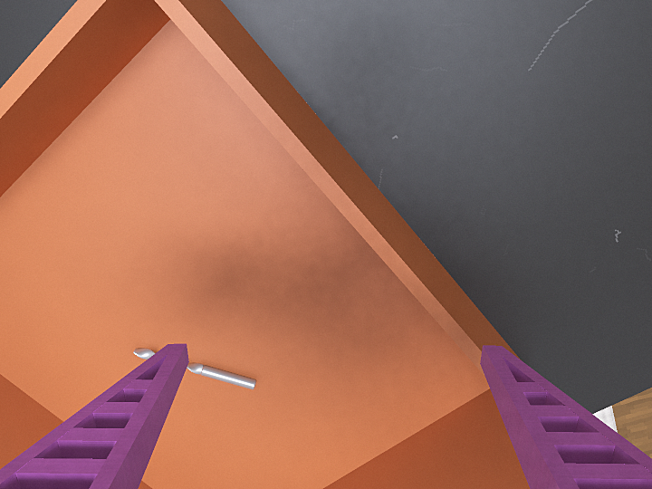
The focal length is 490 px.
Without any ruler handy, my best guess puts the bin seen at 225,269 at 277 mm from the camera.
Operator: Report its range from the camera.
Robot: 240 mm.
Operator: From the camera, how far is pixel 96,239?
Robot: 235 mm.
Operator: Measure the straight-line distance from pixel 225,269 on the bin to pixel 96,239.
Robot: 62 mm.
